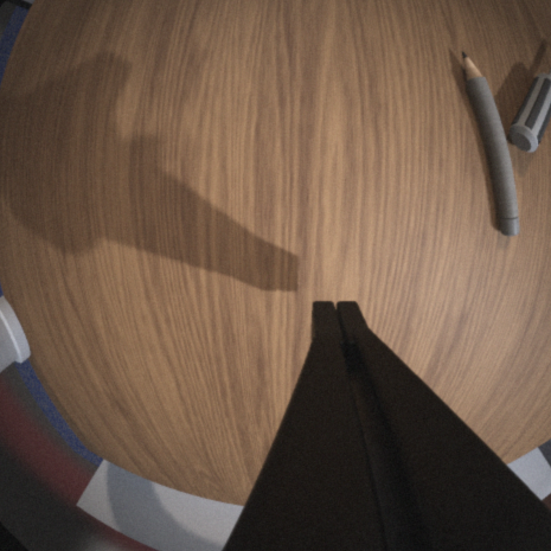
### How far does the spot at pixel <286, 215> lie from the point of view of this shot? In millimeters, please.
107

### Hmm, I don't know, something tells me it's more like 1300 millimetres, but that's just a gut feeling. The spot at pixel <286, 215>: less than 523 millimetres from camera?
Yes.

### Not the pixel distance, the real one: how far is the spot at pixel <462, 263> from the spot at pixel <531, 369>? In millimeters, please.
166

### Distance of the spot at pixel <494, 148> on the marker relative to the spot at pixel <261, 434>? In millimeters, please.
239

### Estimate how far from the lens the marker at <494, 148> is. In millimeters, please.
73

